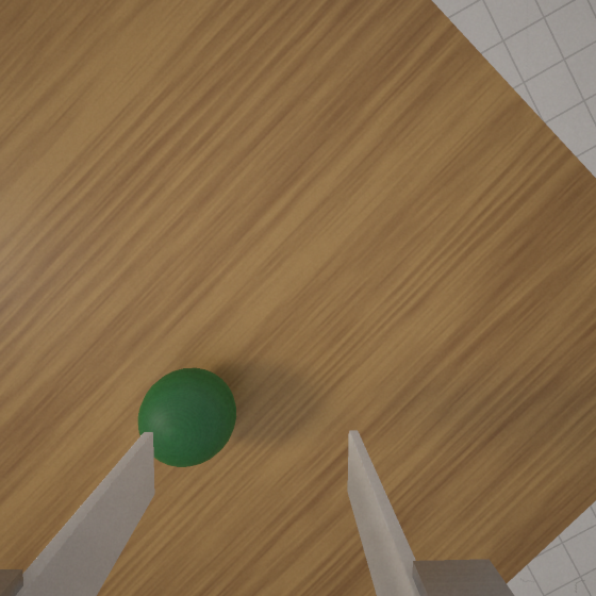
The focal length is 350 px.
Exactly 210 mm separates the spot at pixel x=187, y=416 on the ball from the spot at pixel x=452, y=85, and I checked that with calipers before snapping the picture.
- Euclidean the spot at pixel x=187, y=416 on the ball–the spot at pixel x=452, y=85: 210 mm.
